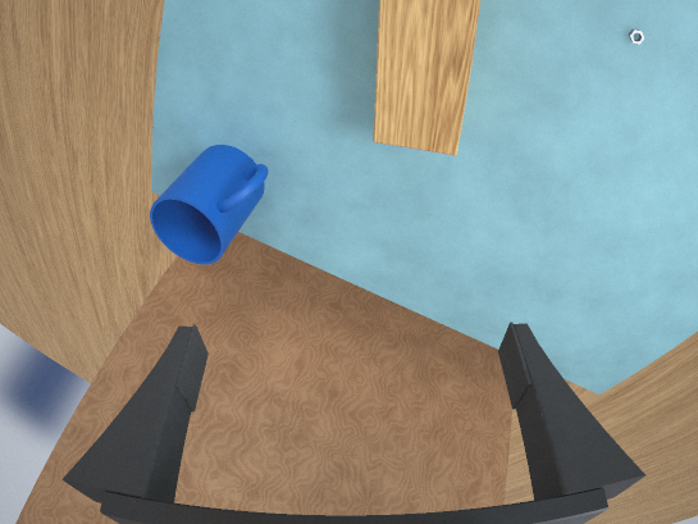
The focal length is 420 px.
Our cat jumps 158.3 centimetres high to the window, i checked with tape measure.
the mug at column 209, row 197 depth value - 33.3 centimetres
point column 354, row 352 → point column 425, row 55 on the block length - 52.7 centimetres
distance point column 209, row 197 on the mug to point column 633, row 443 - 264.6 centimetres
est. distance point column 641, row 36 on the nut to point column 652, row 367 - 177.8 centimetres
